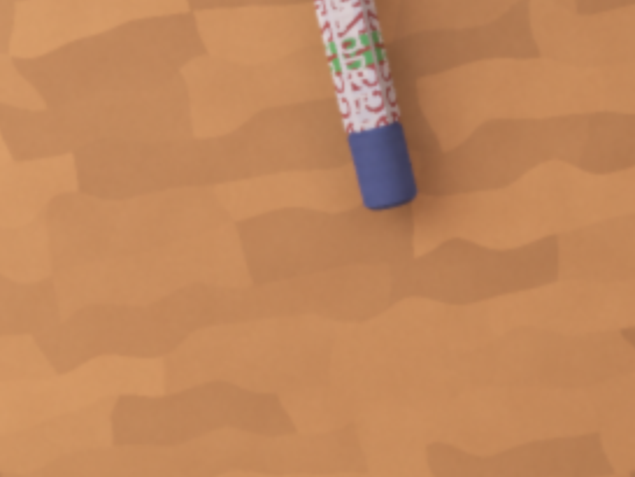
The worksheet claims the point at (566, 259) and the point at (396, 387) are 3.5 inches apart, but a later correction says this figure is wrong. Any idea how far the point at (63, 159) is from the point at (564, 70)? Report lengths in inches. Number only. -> 3.7
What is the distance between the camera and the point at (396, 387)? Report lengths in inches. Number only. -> 8.7
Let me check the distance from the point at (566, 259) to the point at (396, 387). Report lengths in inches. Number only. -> 1.6
